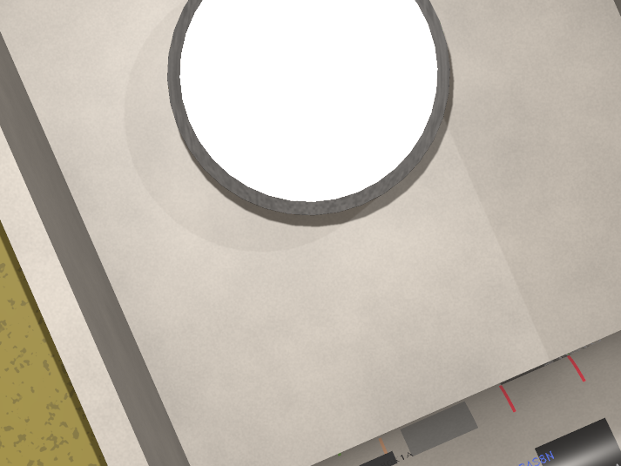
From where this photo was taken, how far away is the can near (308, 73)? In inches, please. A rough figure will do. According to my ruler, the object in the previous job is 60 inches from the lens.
roughly 27 inches
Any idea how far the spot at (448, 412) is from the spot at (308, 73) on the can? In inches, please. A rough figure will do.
roughly 4 inches
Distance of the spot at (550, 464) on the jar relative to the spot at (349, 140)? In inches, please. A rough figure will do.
roughly 4 inches
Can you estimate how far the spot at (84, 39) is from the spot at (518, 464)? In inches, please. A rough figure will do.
roughly 8 inches
